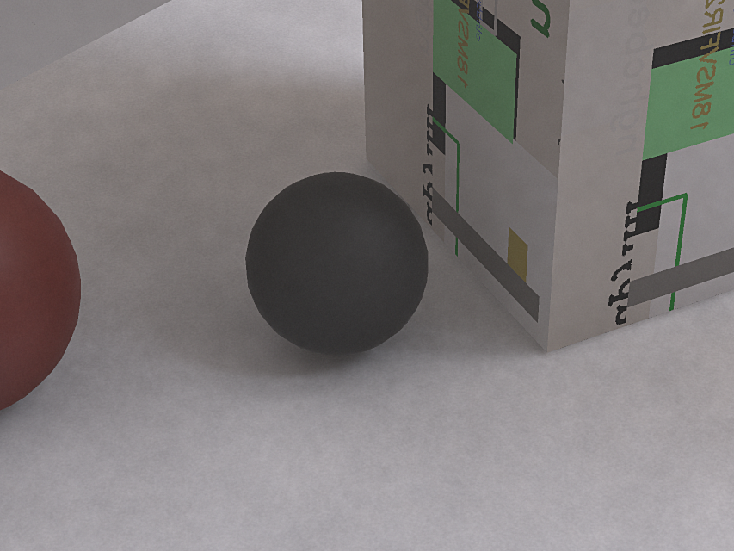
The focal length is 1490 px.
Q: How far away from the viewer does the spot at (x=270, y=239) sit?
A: 33.4cm
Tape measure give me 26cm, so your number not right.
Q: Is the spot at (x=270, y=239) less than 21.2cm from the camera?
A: no
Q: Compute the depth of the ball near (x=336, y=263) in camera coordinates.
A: 25.5cm
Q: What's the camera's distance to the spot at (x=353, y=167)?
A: 32.9cm
